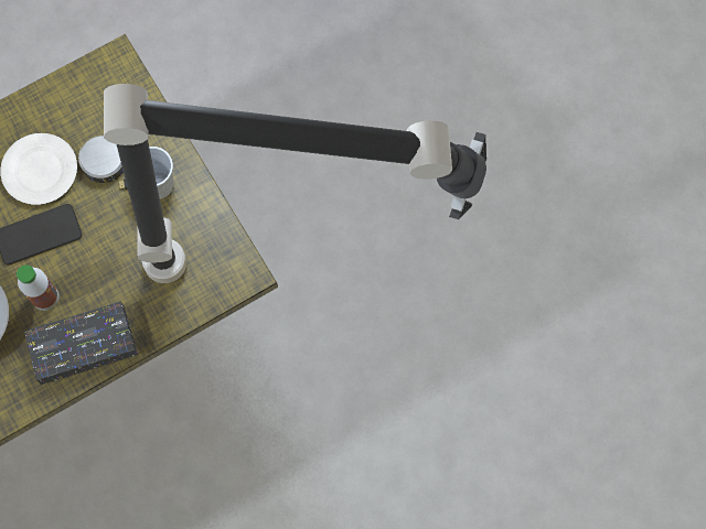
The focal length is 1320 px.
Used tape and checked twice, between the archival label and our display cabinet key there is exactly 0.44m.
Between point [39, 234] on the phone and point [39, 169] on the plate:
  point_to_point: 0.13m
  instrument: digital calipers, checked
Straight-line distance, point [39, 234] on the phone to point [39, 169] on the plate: 0.13m.
